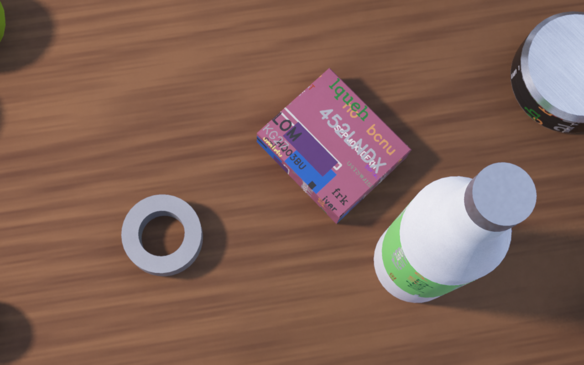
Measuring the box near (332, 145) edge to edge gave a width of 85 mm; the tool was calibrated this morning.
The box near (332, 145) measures 85 mm across.
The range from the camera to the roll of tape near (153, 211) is 620 mm.
